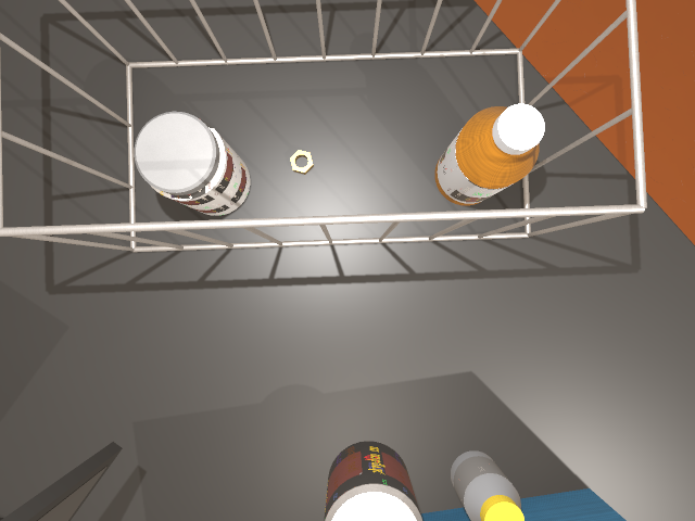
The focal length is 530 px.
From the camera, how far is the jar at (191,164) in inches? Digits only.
14.7
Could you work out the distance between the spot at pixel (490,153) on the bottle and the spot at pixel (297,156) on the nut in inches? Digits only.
7.6
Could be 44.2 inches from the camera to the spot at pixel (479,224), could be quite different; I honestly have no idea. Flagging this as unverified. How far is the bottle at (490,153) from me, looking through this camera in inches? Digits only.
14.4
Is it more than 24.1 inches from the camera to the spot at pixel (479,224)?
no
